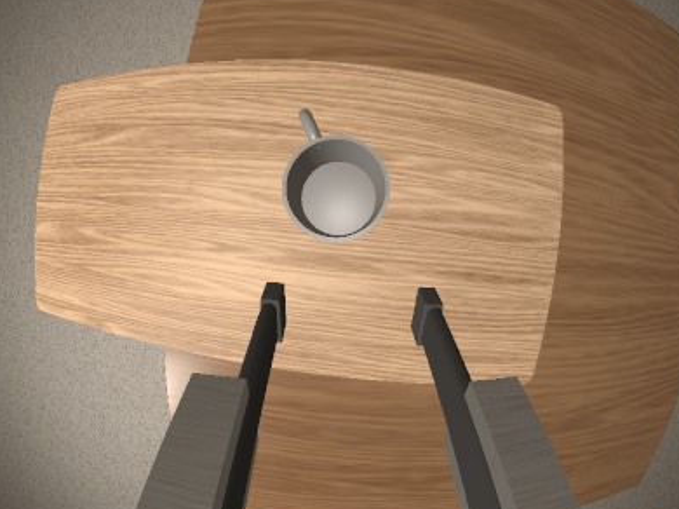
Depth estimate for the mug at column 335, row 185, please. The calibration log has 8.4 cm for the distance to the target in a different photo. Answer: ~29.6 cm.
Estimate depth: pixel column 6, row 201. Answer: ~116.7 cm.
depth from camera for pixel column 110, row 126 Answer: ~30 cm.
